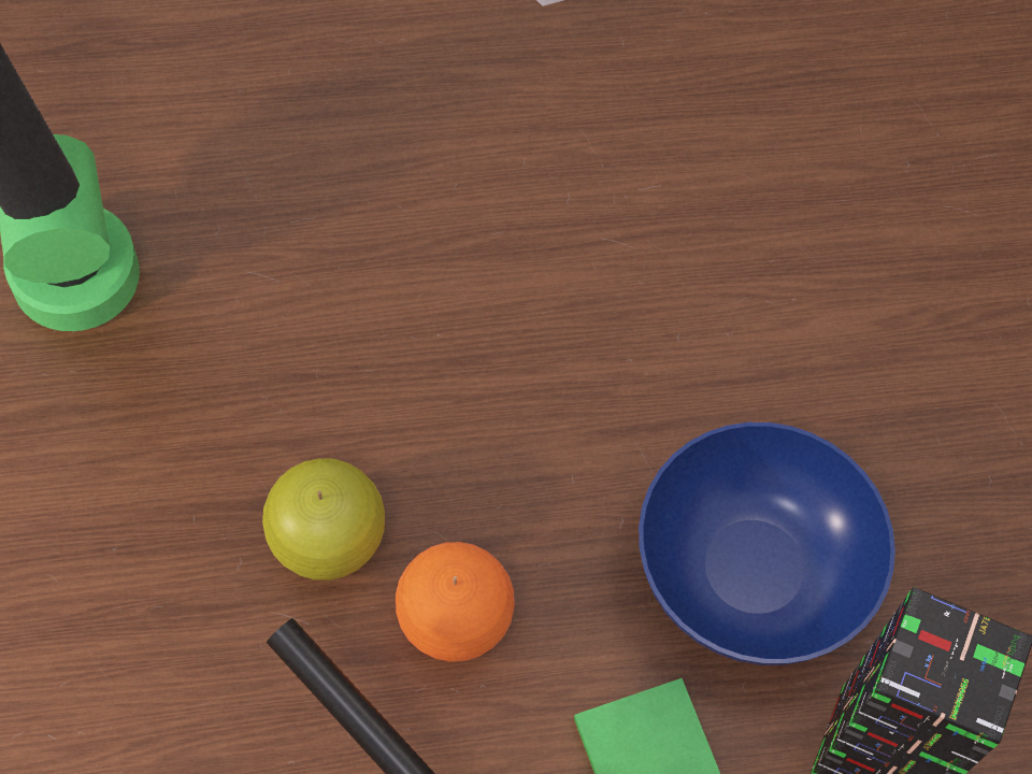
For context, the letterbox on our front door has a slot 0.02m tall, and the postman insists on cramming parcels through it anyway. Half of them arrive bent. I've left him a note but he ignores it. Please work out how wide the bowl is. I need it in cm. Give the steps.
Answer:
Distance from the camera ≈ 118.9 cm
Opposite edges: (640, 543), (893, 543)
Apparent span = 893 − 640 = 253 px
Focal length ≈ 1790 px
Physical span = distance from the camera × apparent span ÷ focal length = 118.9 × 253 ÷ 1790 = 16.8 cm
